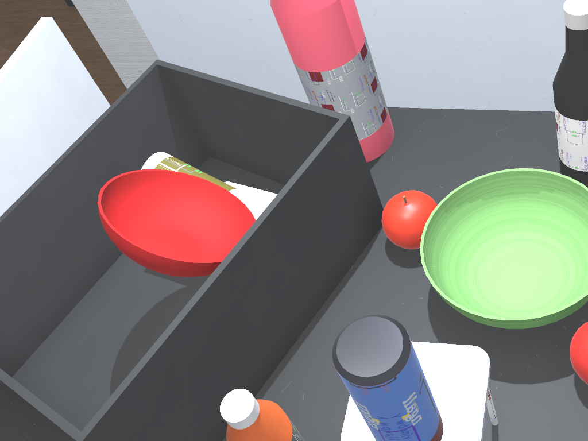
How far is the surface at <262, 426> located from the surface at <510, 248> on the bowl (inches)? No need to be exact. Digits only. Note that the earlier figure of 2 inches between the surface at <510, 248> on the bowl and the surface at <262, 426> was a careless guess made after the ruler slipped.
14

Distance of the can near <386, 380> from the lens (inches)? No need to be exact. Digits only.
20

